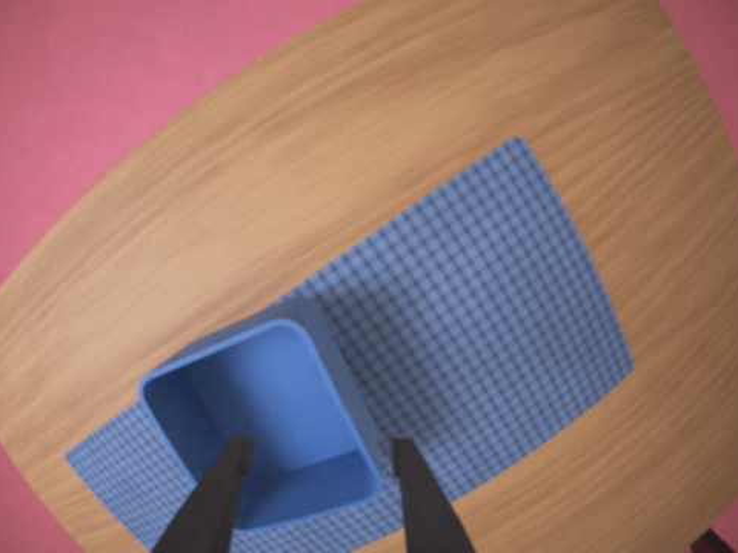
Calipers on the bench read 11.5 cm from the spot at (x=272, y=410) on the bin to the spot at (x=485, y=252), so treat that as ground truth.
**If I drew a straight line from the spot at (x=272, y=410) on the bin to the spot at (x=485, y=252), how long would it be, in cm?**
11.5 cm

